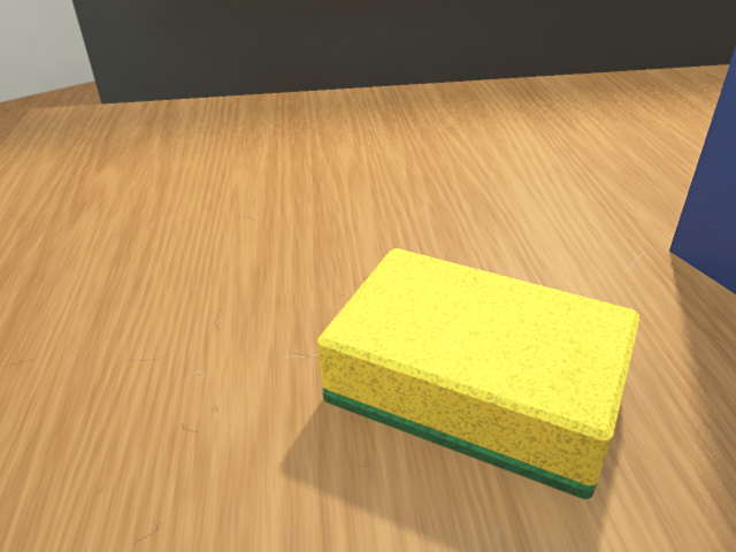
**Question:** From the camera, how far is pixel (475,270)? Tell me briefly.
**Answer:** Depth: 0.232 m.

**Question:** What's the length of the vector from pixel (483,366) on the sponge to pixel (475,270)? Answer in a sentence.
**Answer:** It comes to 0.05 m.

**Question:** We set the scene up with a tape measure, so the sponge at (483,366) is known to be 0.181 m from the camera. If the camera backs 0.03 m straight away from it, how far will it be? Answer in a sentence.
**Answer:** Going by the figure you gave, it's 0.211 m.

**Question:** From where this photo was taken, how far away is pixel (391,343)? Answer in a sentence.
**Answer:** The depth is 0.19 m.

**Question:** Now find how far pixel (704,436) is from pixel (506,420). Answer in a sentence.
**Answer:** I get 0.071 m.

